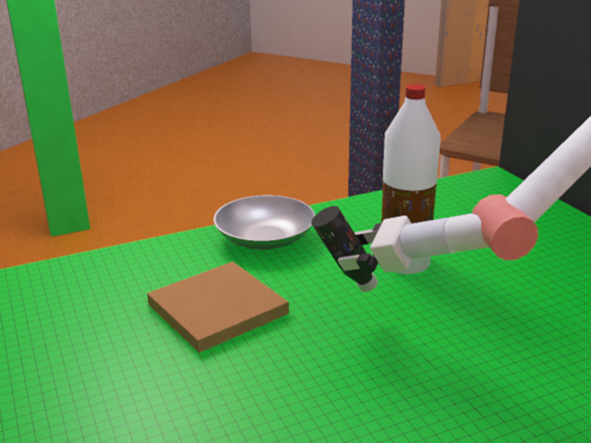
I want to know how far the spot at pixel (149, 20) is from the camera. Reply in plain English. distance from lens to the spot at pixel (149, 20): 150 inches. The spot at pixel (149, 20) has a depth from the camera of 150 inches.
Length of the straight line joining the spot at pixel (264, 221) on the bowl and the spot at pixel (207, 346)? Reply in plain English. The Euclidean distance from the spot at pixel (264, 221) on the bowl to the spot at pixel (207, 346) measures 14.1 inches.
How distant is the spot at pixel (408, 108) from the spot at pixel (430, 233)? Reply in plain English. Measured point to point, the spot at pixel (430, 233) and the spot at pixel (408, 108) are 9.1 inches apart.
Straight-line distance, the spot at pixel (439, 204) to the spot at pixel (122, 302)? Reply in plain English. Measured in 3D, the distance from the spot at pixel (439, 204) to the spot at pixel (122, 302) is 23.5 inches.
